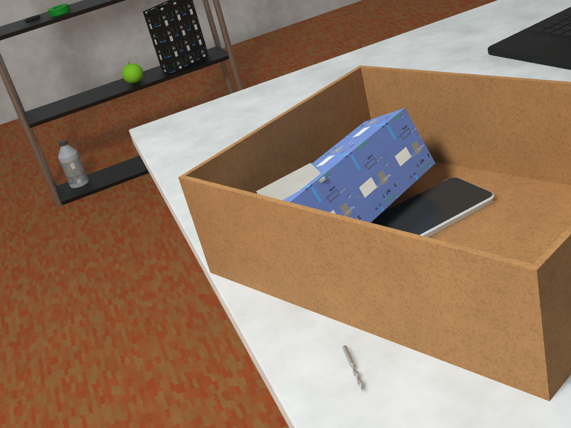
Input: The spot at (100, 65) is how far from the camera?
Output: 377.8 centimetres.
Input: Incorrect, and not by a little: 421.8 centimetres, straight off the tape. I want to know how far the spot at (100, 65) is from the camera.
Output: 421.8 centimetres.
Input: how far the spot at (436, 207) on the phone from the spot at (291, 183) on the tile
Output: 18.3 centimetres.
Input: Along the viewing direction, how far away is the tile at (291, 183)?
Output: 90.5 centimetres.
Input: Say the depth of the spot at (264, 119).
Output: 136.4 centimetres.
